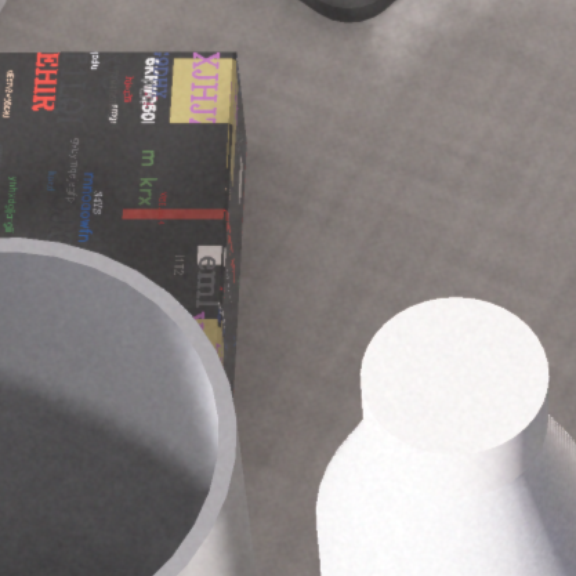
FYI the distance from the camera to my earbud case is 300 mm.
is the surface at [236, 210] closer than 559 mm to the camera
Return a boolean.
False
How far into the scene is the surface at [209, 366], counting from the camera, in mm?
594 mm
